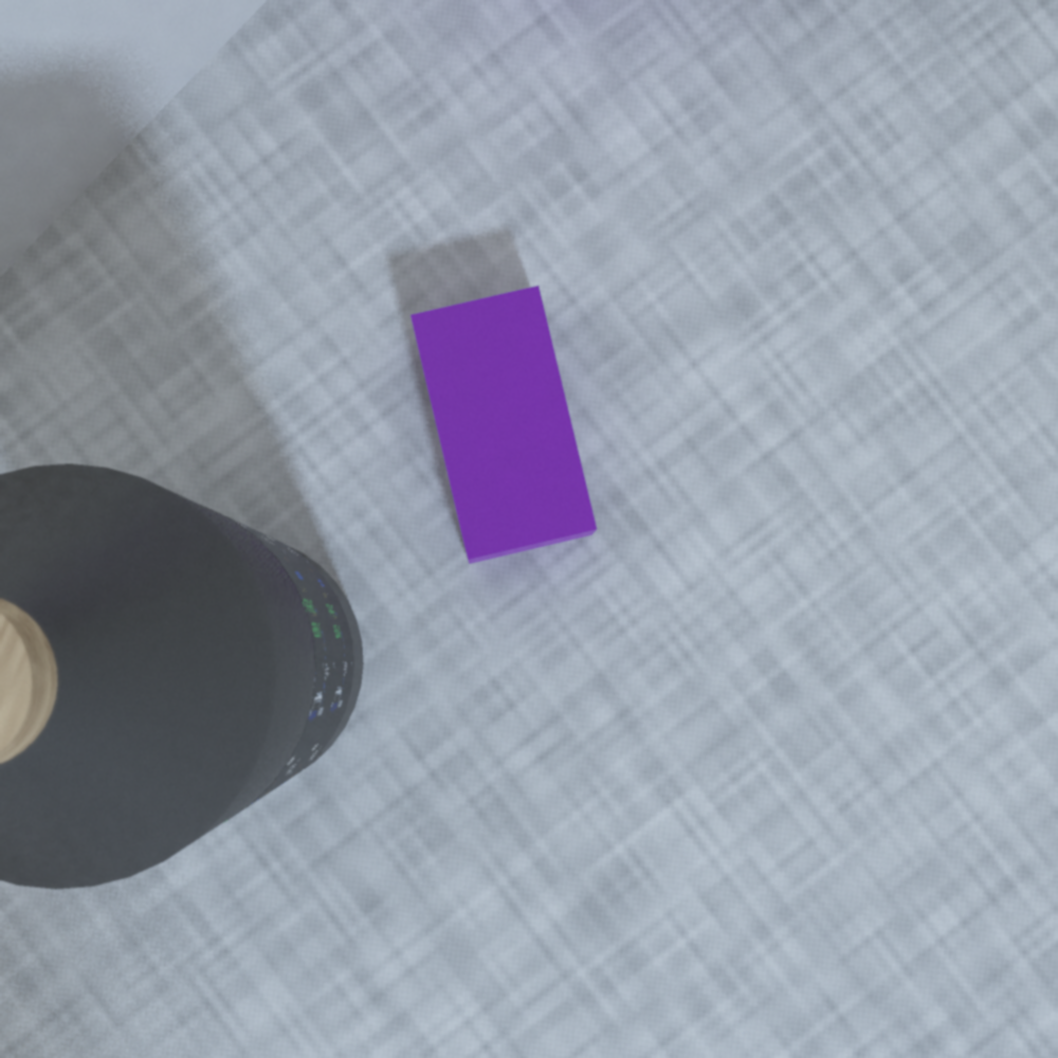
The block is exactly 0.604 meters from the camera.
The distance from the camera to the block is 0.604 meters.
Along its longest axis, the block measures 0.092 meters.
